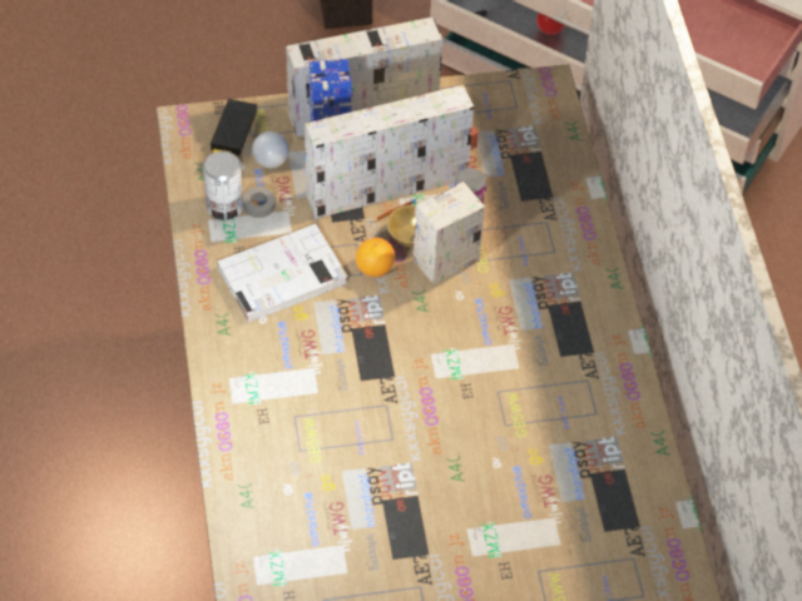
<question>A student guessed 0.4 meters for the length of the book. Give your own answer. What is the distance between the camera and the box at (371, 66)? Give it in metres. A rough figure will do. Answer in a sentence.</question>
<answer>The depth of the box at (371, 66) is 3.7 meters.</answer>
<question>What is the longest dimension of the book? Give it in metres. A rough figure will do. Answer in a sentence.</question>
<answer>The overall length of the book works out to 0.2 meters.</answer>
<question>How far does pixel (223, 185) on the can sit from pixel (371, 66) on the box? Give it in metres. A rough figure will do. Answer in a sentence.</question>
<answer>Measured in 3D, the distance from pixel (371, 66) on the box to pixel (223, 185) on the can is 0.4 meters.</answer>
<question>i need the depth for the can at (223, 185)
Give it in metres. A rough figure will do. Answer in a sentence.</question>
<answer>The can at (223, 185) has a depth from the camera of 3.5 meters.</answer>
